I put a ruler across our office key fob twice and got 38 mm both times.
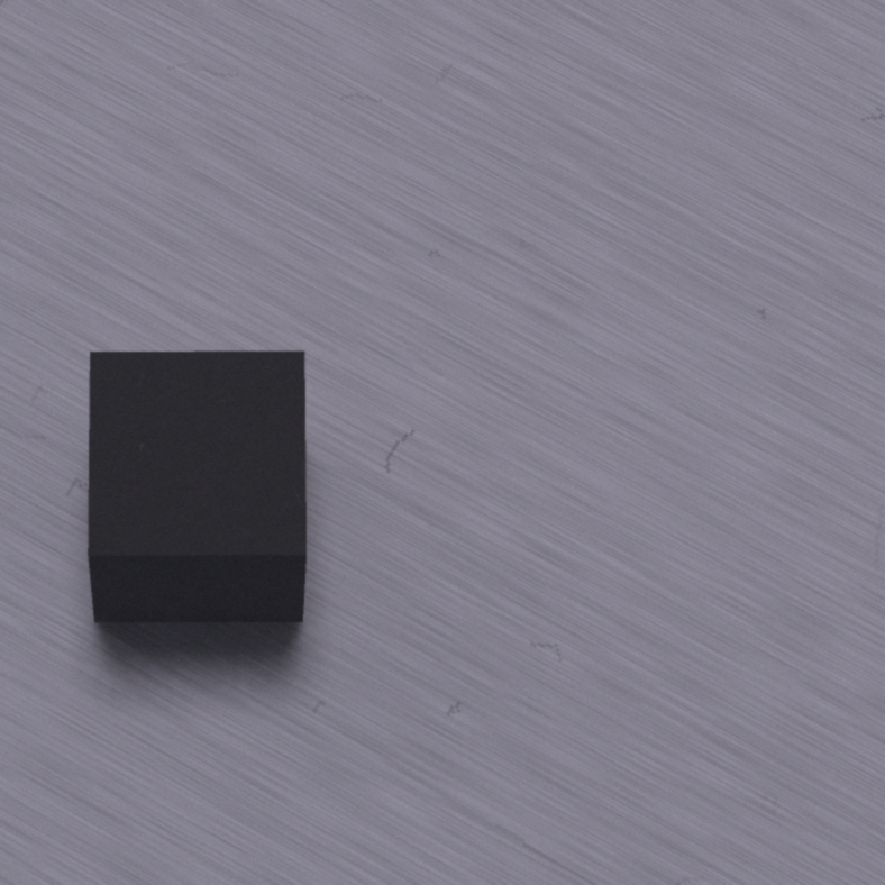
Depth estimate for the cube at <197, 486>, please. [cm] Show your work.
Real span ~ 3.5 cm
Opposite edges: (89, 486), (306, 486)
Apparent span = 306 - 89 = 217 px
Focal length ~ 4300 px
Depth = focal length * real span / apparent span = 4300 * 3.5 / 217 = 69.4 cm
